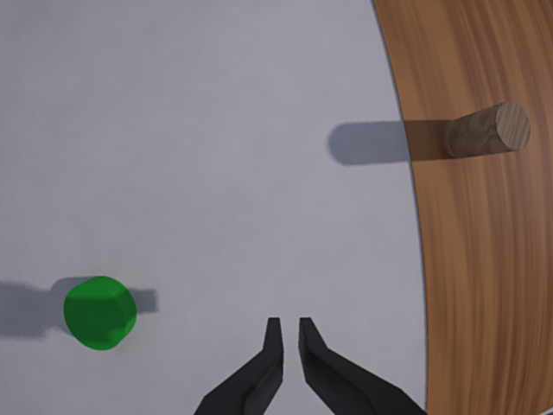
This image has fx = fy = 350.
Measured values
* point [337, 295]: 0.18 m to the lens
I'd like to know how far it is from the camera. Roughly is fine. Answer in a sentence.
I'll go with the given 0.18 m.
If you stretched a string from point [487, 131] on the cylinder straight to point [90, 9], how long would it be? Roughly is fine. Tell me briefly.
Straight line: 0.22 m.
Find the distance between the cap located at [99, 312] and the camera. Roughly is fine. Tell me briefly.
0.16 m from the camera.
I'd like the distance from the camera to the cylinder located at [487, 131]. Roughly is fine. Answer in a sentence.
The camera is 0.13 m from the cylinder located at [487, 131].
